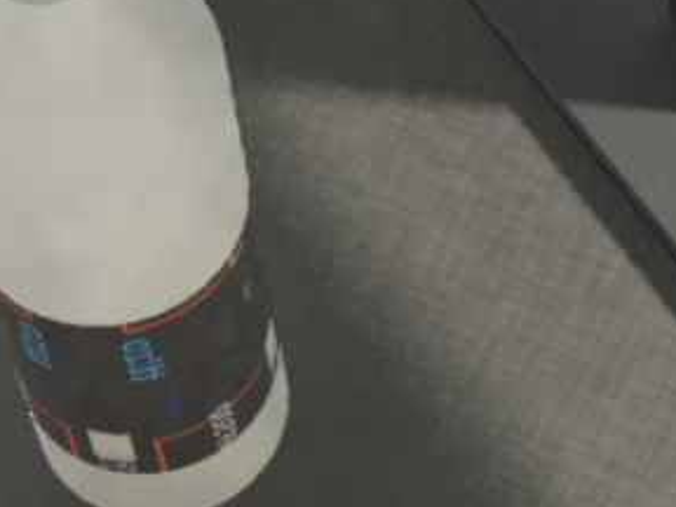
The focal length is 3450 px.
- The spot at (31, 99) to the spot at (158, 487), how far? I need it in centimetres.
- 23.6 cm
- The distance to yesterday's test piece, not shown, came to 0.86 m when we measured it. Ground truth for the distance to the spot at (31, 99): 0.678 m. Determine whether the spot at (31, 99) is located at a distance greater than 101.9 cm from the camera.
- Nope
